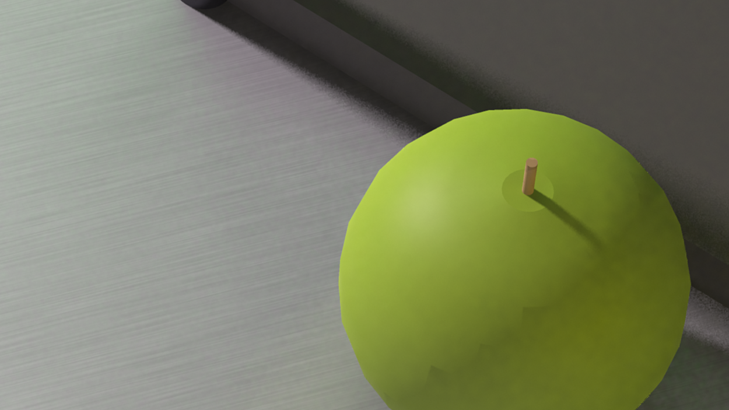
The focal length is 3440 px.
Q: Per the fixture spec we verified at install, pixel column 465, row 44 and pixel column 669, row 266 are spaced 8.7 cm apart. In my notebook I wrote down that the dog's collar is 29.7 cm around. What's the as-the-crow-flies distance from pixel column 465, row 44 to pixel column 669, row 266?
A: 8.7 cm
